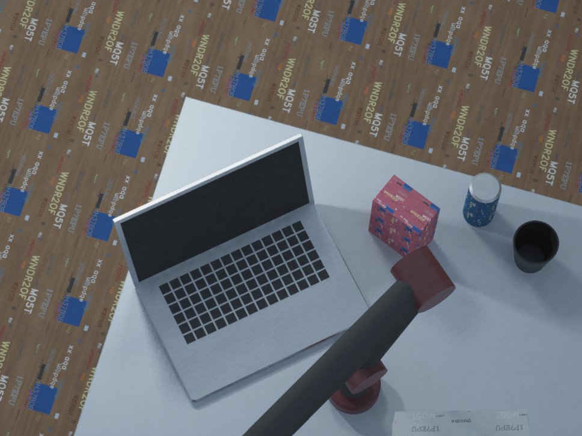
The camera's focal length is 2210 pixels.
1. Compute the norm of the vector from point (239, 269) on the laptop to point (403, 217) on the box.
0.31 meters
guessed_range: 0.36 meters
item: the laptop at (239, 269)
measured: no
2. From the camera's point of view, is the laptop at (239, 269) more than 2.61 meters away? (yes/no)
yes
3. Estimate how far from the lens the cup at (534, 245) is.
3.72 meters
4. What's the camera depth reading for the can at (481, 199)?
3.61 meters
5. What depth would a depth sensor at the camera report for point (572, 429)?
3.63 meters
